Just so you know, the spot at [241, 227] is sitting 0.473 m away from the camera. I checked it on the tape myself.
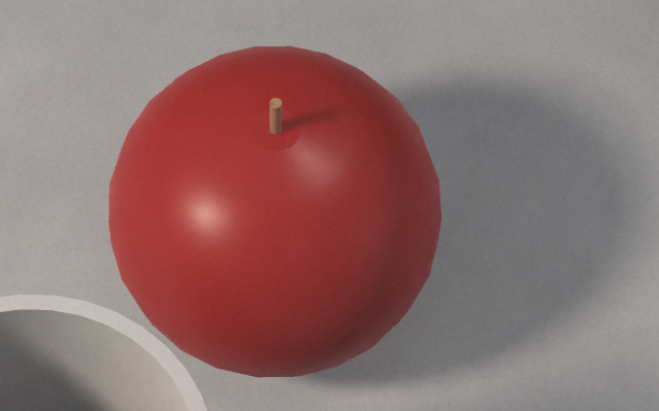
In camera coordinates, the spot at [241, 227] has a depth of 0.473 m.
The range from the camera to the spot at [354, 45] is 0.572 m.
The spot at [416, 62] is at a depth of 0.57 m.
